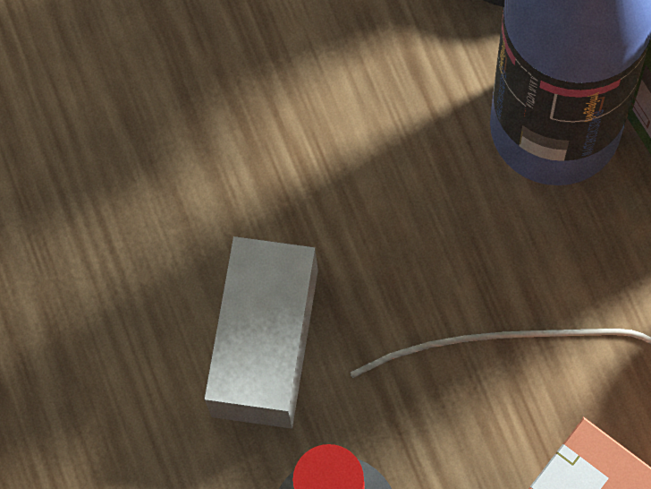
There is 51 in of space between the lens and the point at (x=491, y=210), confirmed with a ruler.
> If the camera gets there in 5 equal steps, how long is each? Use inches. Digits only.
10.2
